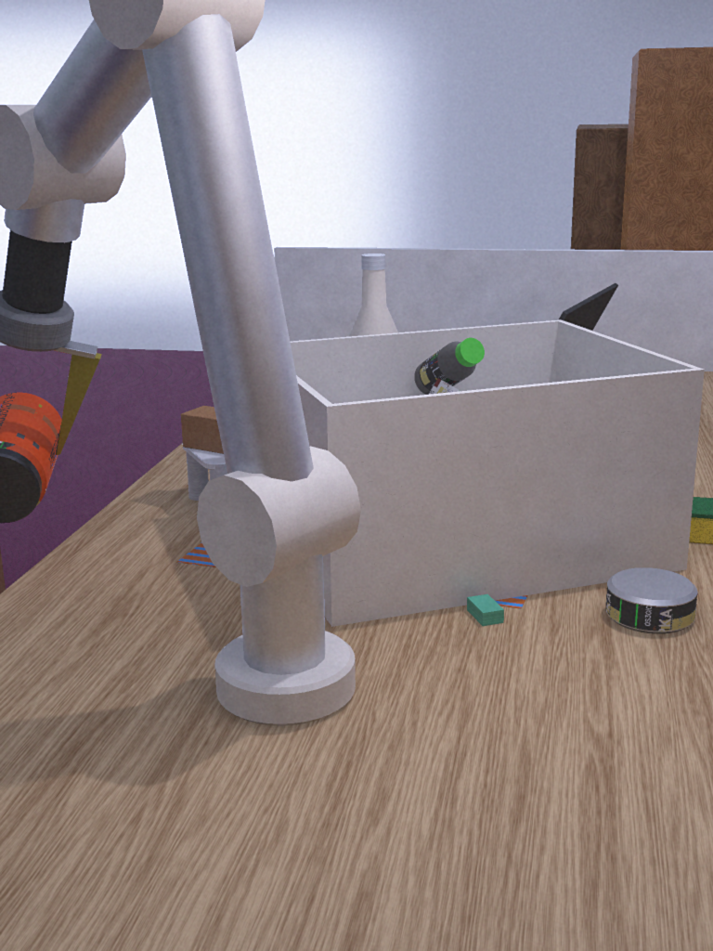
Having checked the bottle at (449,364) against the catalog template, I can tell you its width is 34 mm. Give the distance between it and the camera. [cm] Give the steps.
Real size = 3.4 cm (given)
Edges: (439, 350), (459, 381)
Apparent size = √((459 − 439)² + (381 − 350)²) = 37 px
Focal length ≈ 1090 px
Depth = focal length × real size ÷ apparent size = 1090 × 3.4 ÷ 37 = 100.2 cm
